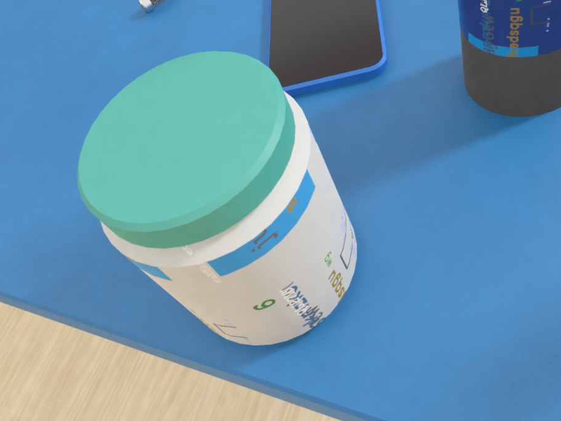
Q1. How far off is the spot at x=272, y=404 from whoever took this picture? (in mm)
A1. 1144 millimetres

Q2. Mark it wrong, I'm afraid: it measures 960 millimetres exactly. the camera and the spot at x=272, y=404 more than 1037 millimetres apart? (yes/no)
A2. no

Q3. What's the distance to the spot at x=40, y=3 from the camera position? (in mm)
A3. 422 millimetres

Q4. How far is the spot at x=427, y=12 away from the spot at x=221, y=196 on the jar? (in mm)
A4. 193 millimetres

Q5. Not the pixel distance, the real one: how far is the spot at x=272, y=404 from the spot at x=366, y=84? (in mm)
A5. 801 millimetres

